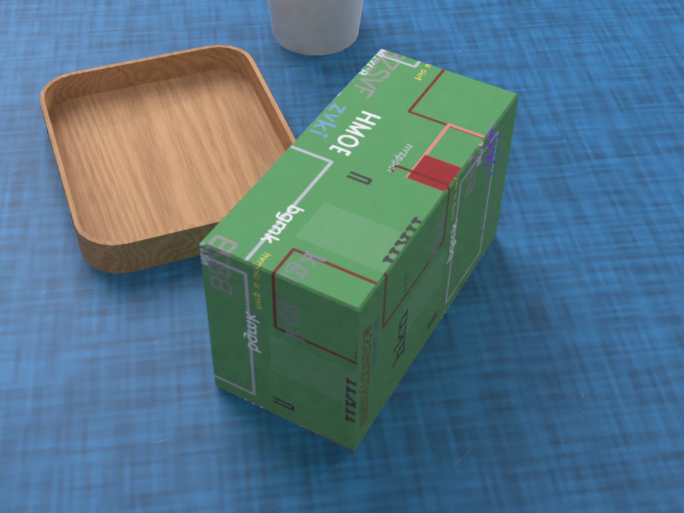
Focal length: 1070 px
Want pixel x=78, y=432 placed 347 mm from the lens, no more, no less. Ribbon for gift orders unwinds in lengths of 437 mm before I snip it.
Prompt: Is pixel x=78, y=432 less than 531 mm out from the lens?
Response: Yes.

